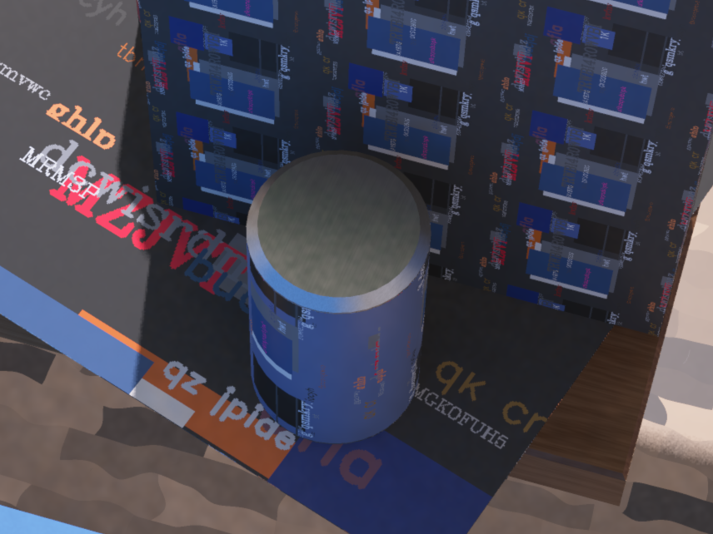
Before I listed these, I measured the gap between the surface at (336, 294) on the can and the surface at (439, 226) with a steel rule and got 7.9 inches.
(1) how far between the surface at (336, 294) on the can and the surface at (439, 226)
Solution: It's 7.9 inches, as stated.
